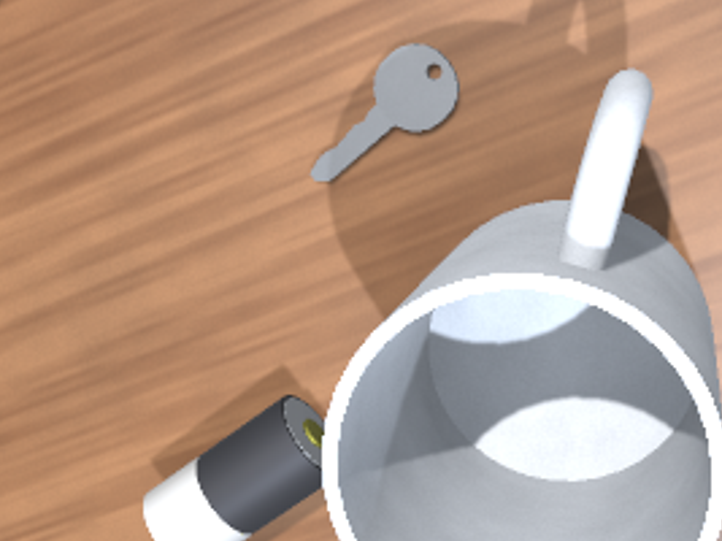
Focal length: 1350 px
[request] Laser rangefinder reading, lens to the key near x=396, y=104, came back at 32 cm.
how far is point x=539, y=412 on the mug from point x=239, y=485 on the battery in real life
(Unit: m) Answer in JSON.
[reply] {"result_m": 0.074}
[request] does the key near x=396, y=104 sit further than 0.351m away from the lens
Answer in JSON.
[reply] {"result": false}
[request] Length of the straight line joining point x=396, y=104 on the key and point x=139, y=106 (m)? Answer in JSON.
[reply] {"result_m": 0.064}
